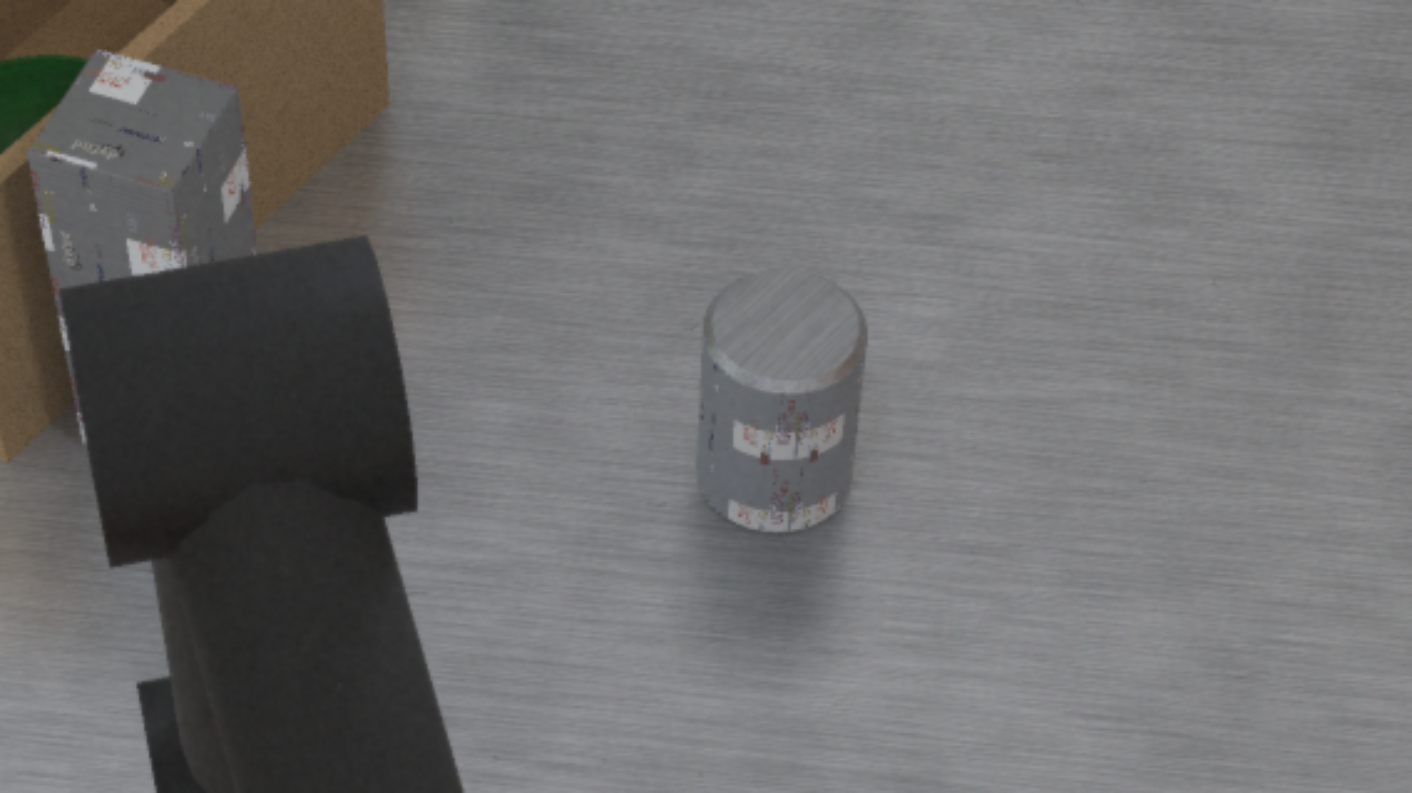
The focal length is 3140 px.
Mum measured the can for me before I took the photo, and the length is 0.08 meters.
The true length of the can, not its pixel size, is 0.08 meters.
